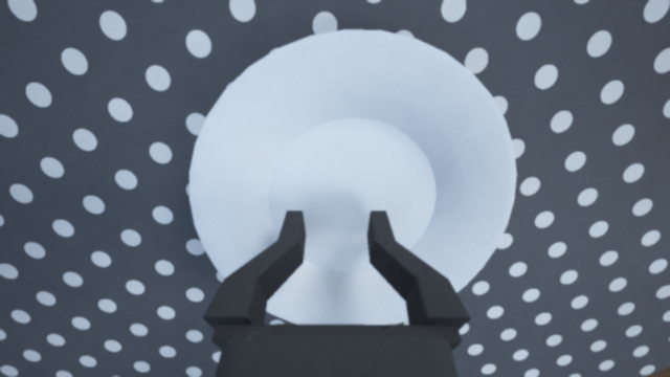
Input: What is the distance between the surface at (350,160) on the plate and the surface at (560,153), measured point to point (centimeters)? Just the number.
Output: 10.6
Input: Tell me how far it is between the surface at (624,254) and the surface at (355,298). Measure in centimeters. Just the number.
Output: 16.1
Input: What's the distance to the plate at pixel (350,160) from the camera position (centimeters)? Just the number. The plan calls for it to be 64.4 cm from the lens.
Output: 13
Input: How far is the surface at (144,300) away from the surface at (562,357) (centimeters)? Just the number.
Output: 28
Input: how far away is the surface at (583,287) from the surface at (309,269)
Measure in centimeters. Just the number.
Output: 17
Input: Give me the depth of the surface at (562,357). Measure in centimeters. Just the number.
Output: 19.1
